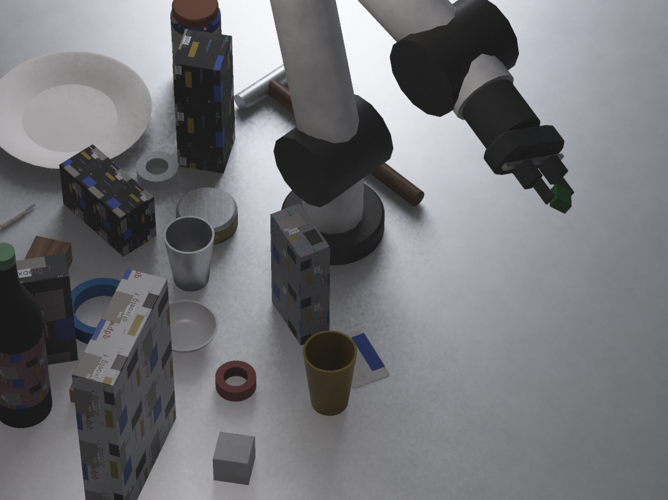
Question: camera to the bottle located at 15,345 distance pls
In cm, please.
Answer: 320cm

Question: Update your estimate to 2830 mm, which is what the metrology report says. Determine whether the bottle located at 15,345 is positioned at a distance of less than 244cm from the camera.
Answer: no

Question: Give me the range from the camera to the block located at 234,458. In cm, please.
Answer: 286cm

